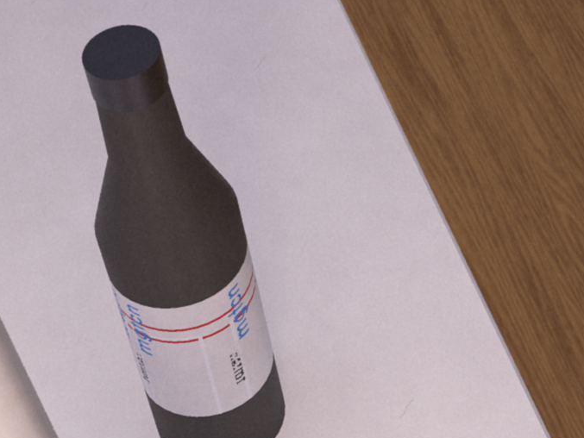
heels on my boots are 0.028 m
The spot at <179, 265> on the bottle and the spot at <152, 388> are 0.093 m apart.
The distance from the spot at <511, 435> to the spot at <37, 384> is 0.227 m.
